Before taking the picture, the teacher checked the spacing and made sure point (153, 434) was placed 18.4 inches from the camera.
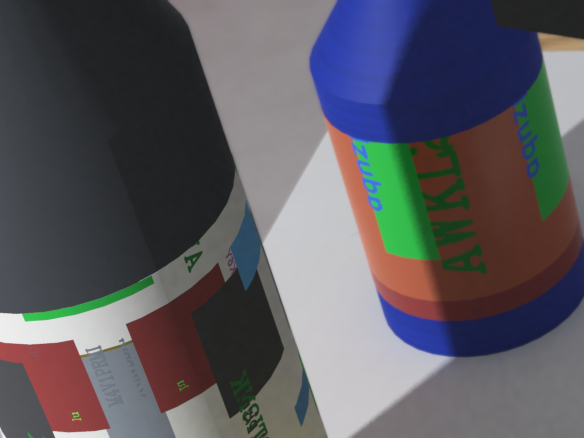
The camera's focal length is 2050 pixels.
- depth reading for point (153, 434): 18.4 inches
